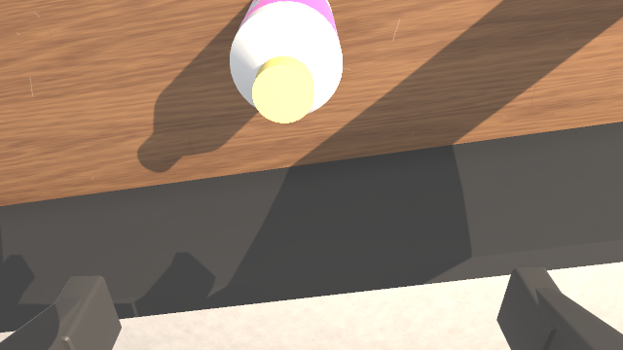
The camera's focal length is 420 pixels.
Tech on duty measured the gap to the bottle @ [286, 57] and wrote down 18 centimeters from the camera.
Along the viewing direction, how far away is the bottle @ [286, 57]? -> 18 centimeters
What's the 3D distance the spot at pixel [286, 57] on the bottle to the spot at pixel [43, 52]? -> 20.7 centimeters
